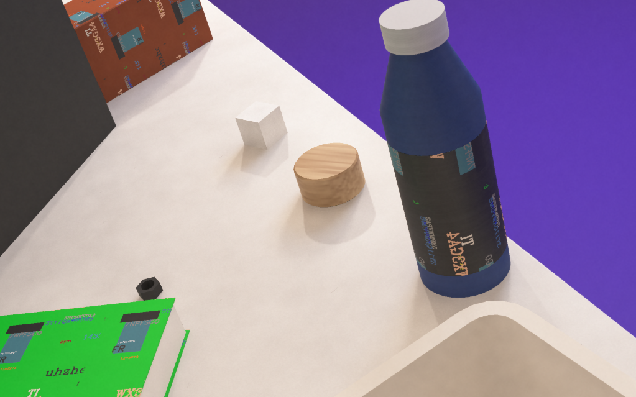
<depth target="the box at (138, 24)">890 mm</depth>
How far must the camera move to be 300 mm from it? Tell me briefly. It works out to 590 mm.
